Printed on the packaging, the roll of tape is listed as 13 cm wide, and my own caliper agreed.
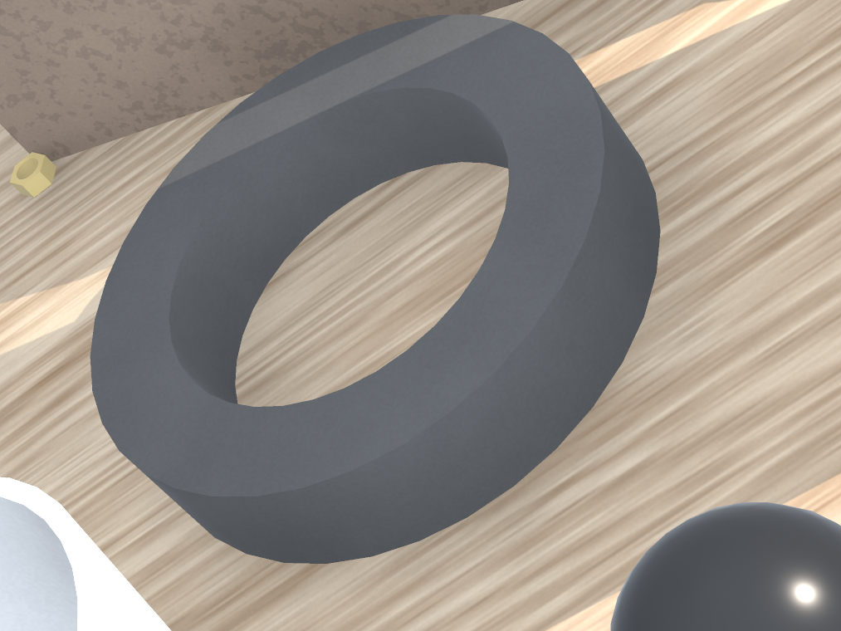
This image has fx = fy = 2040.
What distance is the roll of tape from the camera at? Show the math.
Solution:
True size ~ 13.0 cm (given)
Opposite edges: (159, 487), (599, 98)
Size in pixels = sqrt((599 - 159)**2 + (487 - 98)**2) = 587 px
Distance from the camera = focal length * true size / size in pixels = 2040 * 13.0 / 587 = 45.2 cm
